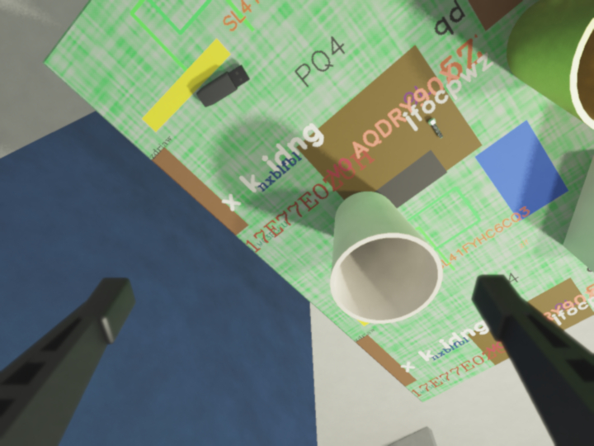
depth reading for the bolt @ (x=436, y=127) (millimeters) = 310
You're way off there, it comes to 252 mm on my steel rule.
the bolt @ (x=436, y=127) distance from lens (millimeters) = 252
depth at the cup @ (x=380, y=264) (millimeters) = 274
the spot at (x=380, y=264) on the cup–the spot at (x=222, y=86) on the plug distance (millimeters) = 159
